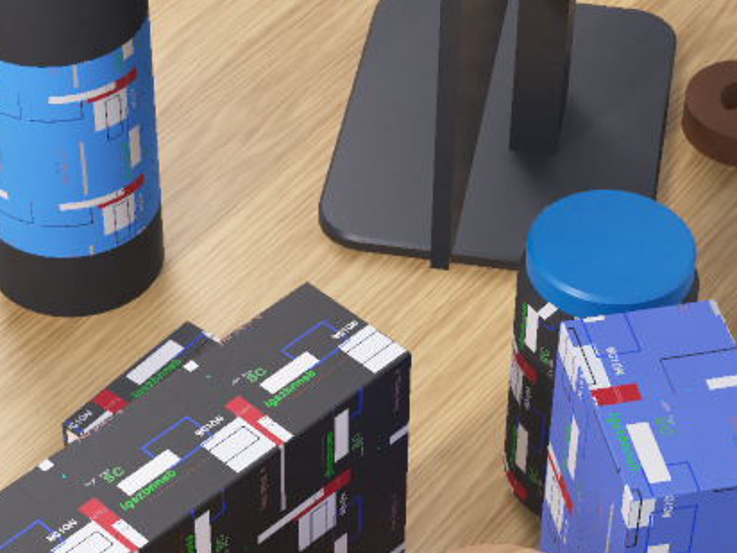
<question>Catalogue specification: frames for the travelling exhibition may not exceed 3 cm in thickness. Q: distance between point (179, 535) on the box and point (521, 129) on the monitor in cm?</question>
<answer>It's about 43 cm.</answer>
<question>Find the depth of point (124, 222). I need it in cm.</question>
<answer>It's 113.1 cm away.</answer>
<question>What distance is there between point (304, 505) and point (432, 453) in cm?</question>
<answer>That's roughly 18.4 cm.</answer>
